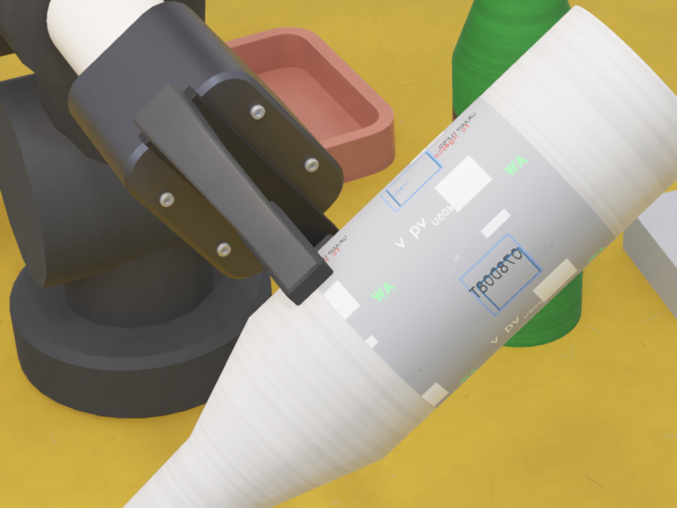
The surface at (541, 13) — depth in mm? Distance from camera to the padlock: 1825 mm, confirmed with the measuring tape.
Approximately 856 mm.
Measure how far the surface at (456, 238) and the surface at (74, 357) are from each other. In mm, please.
Approximately 346 mm.
